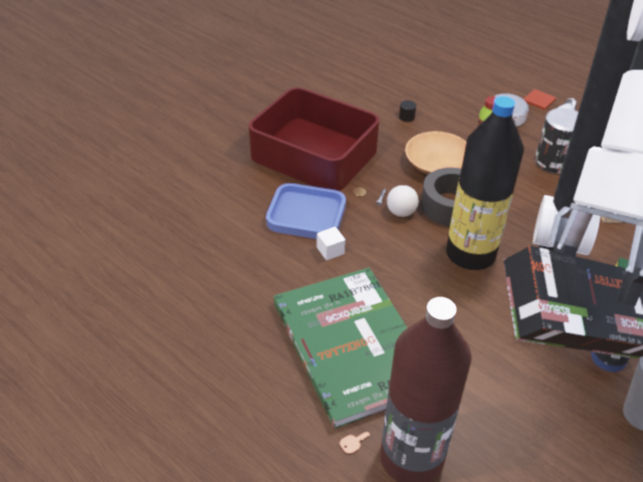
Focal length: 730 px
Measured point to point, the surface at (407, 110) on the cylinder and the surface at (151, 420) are 84.5 centimeters apart.
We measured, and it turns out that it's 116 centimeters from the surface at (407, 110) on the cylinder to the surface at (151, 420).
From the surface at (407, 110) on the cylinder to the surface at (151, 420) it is 116 centimeters.
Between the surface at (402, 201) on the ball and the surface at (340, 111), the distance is 39.3 centimeters.
